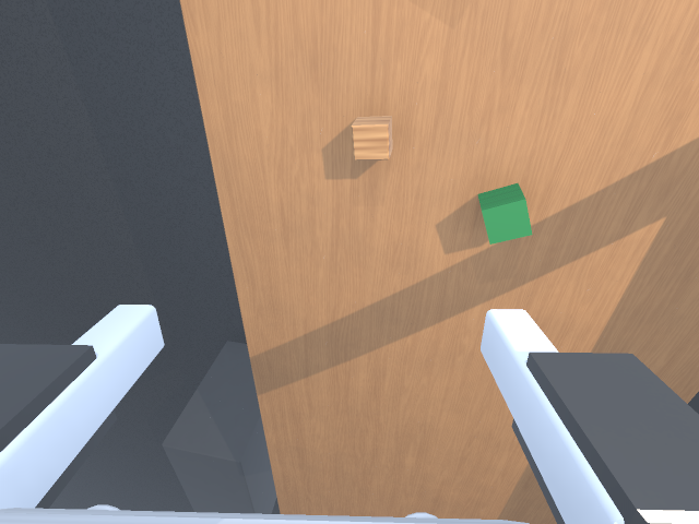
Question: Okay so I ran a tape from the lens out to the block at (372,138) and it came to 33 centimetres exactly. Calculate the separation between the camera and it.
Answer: 33 centimetres.

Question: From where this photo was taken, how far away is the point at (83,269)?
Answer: 175 centimetres.

